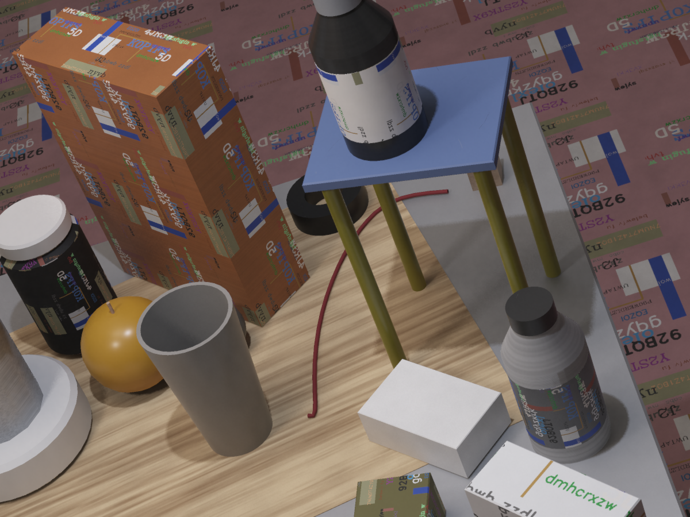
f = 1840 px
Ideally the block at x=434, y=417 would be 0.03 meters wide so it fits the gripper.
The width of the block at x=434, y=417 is 0.06 meters.
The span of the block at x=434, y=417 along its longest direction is 0.09 meters.
